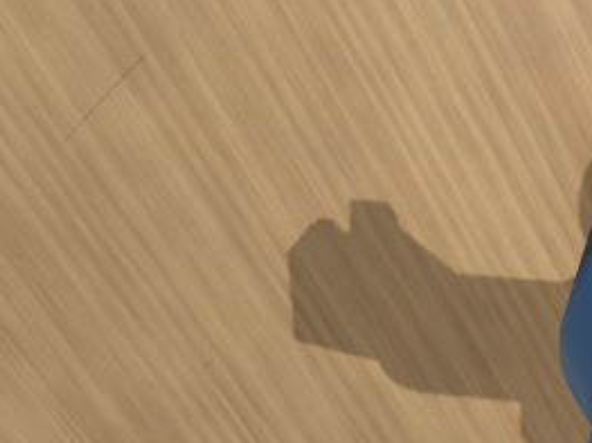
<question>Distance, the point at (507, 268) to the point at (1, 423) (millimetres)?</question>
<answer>199</answer>
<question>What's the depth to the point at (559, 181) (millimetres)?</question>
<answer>286</answer>
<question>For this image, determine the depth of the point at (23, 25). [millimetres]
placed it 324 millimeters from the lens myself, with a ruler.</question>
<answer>324</answer>
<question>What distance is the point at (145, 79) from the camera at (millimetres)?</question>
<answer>317</answer>
